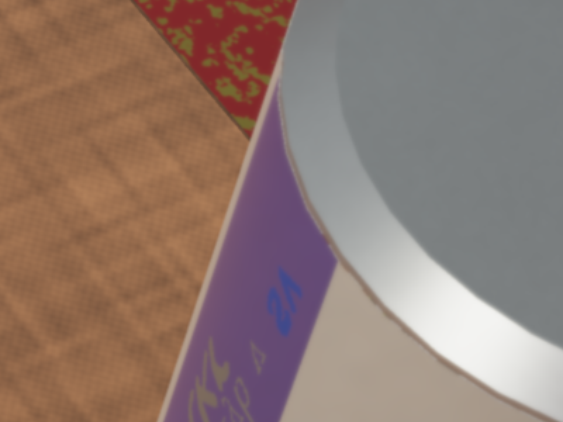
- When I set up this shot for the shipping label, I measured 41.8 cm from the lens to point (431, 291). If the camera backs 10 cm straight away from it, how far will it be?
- 51.8 cm.
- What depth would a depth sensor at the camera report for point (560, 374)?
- 41.5 cm.
